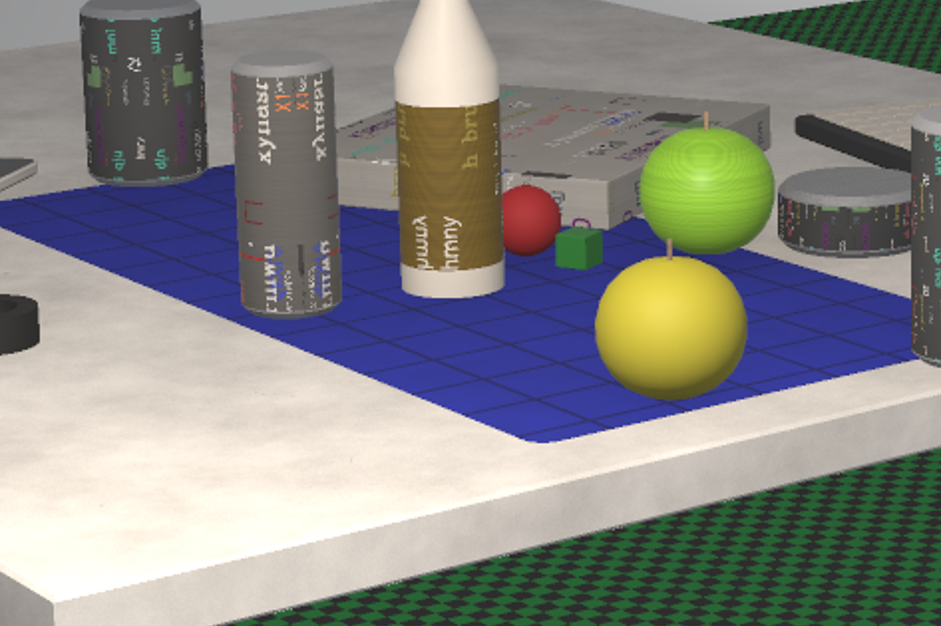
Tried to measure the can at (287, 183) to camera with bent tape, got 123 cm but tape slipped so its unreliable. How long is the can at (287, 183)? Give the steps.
Distance ≈ 172.3 cm
Endpoints: (281, 50), (291, 316)
Span in pixels = √((291 - 281)² + (316 - 50)²) = 266 px
Focal length ≈ 3330 px
Actual span = distance × span in pixels / focal length = 172.3 × 266 / 3330 = 13.8 cm
